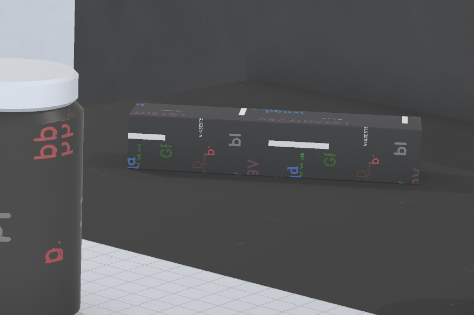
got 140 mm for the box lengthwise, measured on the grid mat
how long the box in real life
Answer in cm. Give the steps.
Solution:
True span = 14.0 cm (given)
There's nothing to calculate: the length is 14.0 cm.
